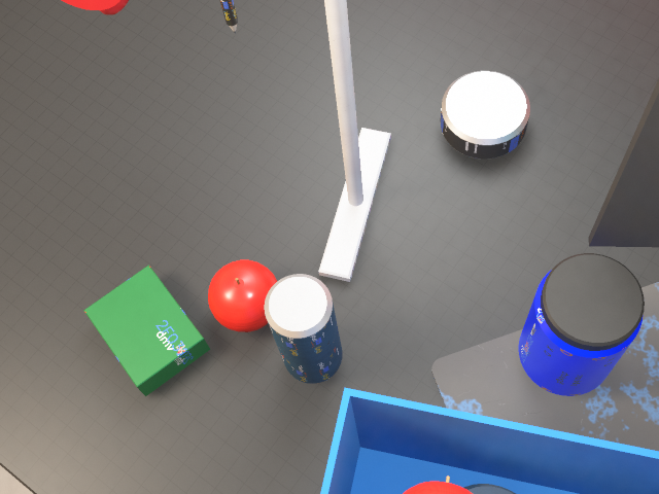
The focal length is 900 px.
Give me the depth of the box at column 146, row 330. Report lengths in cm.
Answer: It's 80.3 cm away.
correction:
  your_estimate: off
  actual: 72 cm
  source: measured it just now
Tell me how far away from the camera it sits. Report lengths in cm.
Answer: From what you told me, 72 cm.
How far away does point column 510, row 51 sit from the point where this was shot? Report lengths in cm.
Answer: 83.9 cm.
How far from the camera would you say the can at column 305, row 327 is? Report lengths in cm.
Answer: 61.4 cm from the camera.
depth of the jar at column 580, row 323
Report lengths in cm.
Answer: The camera is 59.8 cm from the jar at column 580, row 323.
